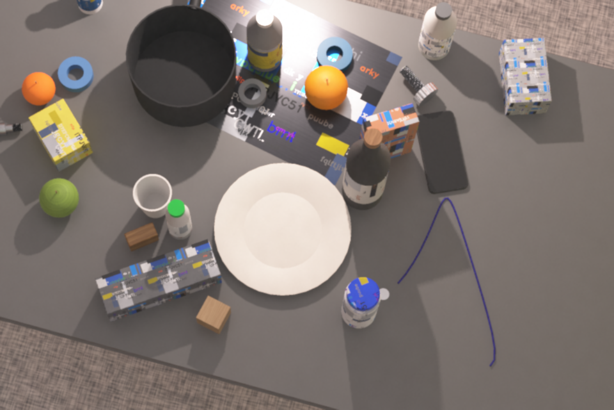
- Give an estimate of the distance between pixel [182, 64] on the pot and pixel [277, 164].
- 0.27 m
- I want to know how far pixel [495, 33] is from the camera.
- 3.82 m
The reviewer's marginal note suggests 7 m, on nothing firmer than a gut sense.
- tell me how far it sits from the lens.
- 3.82 m
